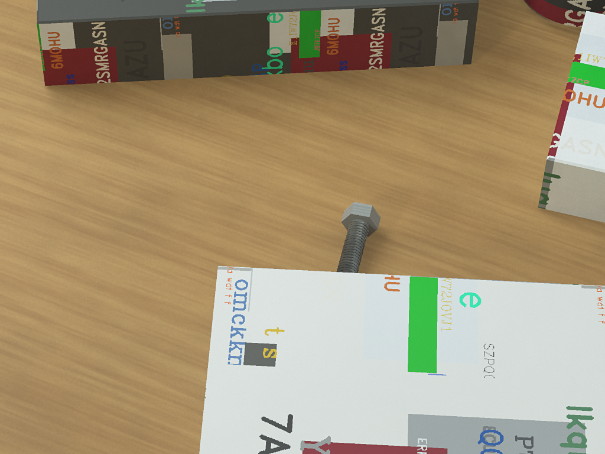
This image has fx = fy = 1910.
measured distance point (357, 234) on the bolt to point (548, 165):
0.08 m.
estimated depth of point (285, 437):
0.65 m.
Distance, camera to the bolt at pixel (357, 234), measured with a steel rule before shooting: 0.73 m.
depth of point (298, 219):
0.75 m.
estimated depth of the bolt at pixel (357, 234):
0.73 m.
